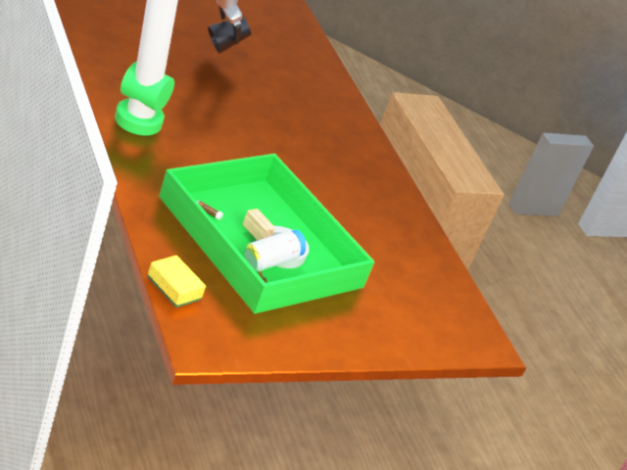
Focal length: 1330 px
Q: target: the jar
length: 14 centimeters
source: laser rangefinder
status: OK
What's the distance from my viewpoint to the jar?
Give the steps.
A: Actual size = 14.0 cm (your figure)
Endpoints: (246, 260), (304, 240)
Apparent size = √((304 - 246)² + (260 - 240)²) = 61 px
Depth = focal length × actual size / apparent size = 1330 × 14.0 / 61 = 305.2 cm
